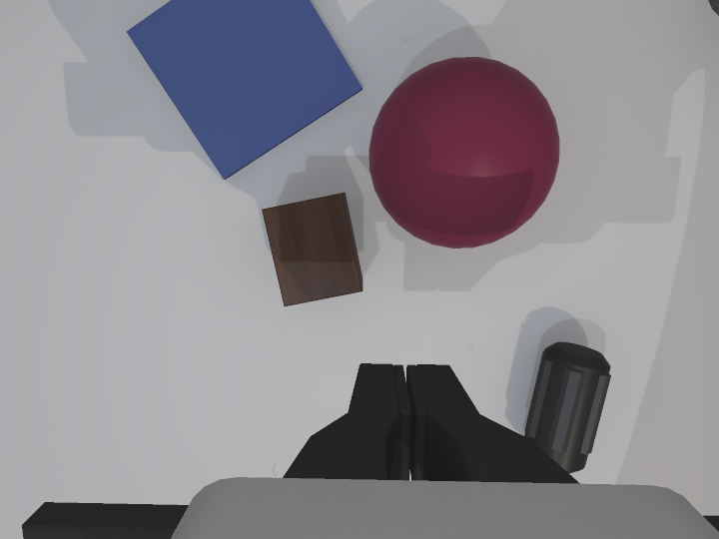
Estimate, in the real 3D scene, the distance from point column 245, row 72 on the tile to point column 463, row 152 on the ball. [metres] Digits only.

0.091

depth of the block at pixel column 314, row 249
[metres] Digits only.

0.162

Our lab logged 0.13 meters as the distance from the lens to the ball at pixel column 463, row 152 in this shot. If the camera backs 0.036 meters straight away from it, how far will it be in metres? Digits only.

0.166

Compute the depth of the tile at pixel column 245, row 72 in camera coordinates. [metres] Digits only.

0.18

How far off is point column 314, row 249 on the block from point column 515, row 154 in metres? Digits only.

0.07

